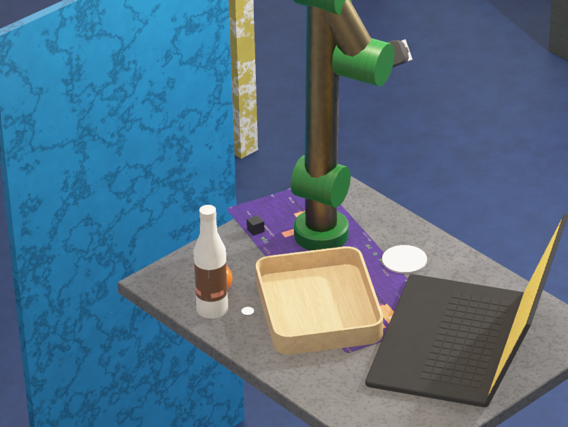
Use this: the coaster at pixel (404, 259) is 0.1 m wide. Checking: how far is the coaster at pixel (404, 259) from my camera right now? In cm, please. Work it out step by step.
Actual size ≈ 10.0 cm (your figure)
Edges: (382, 259), (426, 259)
Size in pixels = 426 - 382 = 44 px
Focal length ≈ 2330 px
Distance from the camera = focal length · actual size / size in pixels = 2330 · 10.0 / 44 = 529.5 cm
